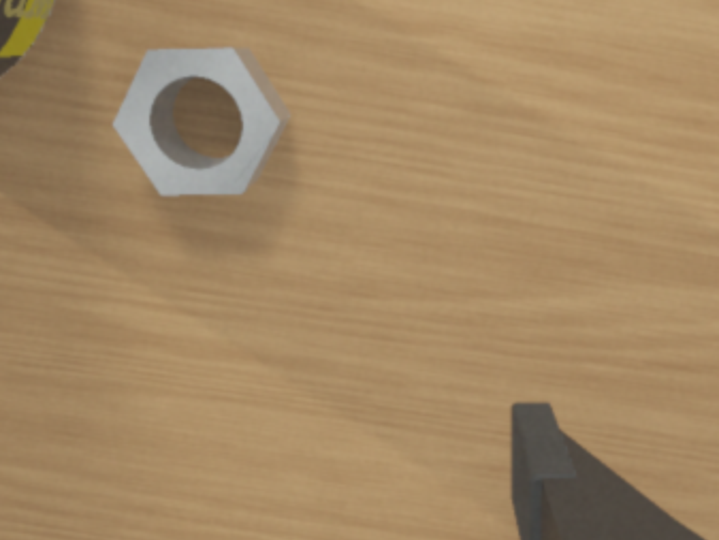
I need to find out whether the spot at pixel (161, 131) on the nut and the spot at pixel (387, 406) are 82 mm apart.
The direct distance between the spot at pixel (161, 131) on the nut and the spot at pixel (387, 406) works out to 73 mm.
